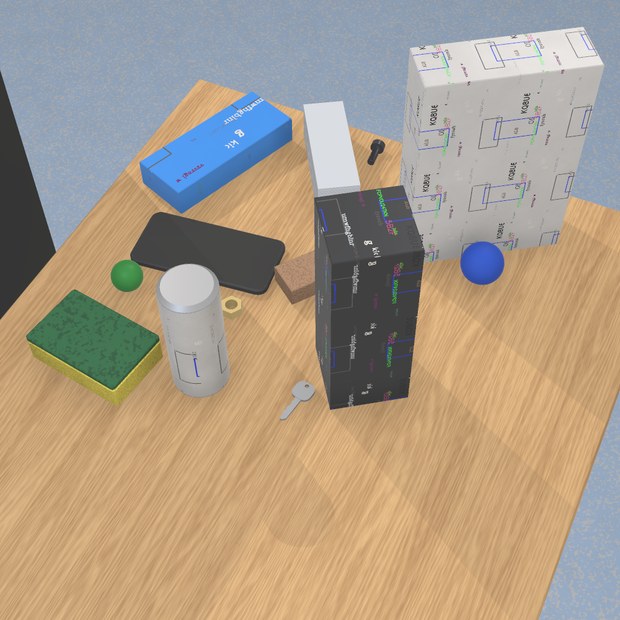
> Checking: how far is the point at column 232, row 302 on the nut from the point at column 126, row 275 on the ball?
around 0.105 meters
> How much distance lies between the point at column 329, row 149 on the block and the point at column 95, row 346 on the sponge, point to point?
around 0.325 meters
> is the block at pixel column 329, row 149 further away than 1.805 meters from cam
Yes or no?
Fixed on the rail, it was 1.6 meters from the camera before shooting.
no
